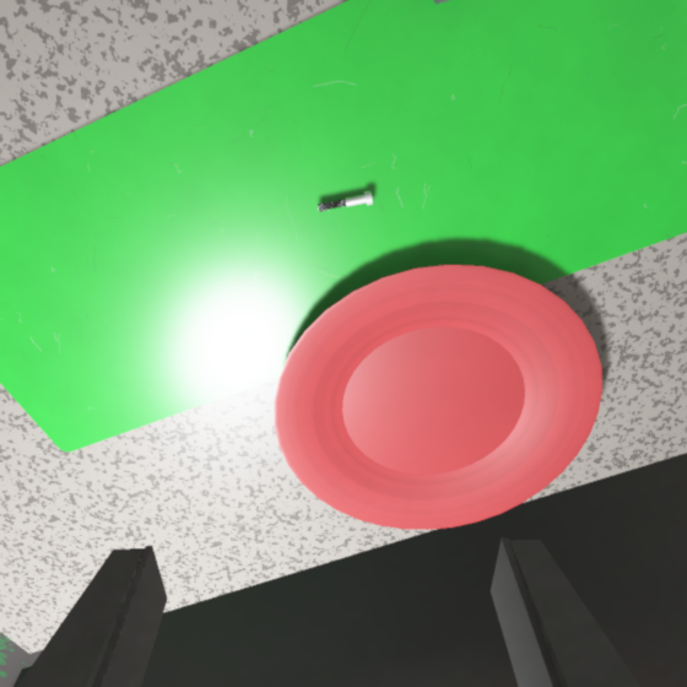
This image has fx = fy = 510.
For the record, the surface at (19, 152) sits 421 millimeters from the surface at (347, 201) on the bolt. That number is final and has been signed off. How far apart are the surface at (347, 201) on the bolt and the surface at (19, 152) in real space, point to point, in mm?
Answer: 421 millimeters
